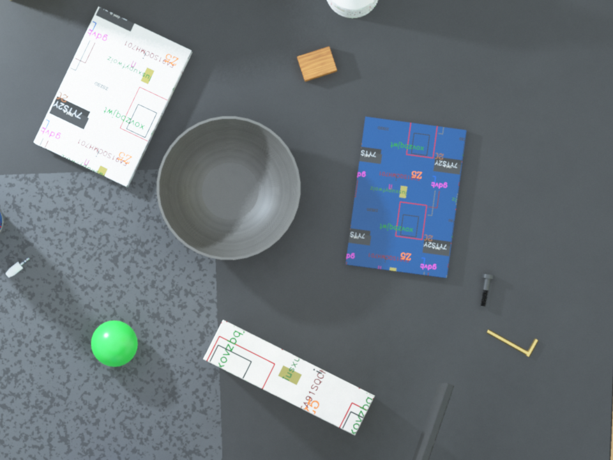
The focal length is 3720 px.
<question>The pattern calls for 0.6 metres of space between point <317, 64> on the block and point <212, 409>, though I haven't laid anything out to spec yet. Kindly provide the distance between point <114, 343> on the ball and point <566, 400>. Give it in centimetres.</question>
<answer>56</answer>
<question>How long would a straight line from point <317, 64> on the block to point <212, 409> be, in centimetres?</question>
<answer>44</answer>
